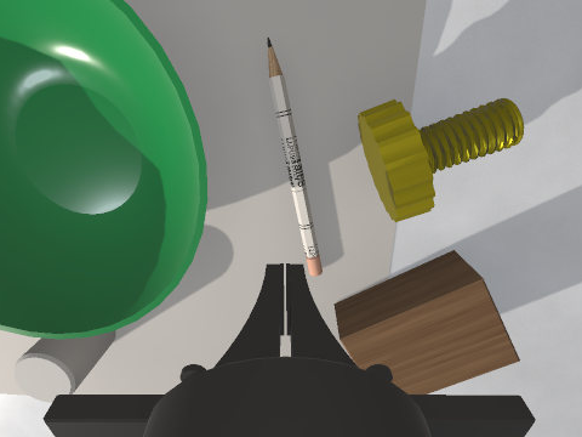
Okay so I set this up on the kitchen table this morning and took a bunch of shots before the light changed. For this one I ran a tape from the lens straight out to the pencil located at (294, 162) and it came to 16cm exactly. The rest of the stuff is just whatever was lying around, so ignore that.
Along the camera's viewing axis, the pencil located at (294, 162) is 16cm out.
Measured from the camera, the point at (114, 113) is 15.7cm away.
